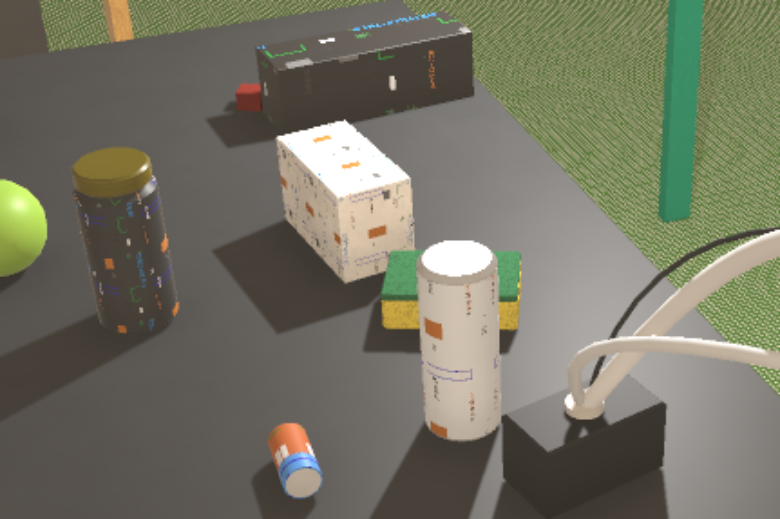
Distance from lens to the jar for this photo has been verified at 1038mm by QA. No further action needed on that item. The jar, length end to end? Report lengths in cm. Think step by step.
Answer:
Distance ≈ 103.8 cm (given)
Edges: (107, 150), (144, 334)
Size in the image = √((144 − 107)² + (334 − 150)²) = 188 px
Focal length ≈ 1380 px
Physical size = distance × size in the image ÷ focal length = 103.8 × 188 ÷ 1380 = 14.1 cm
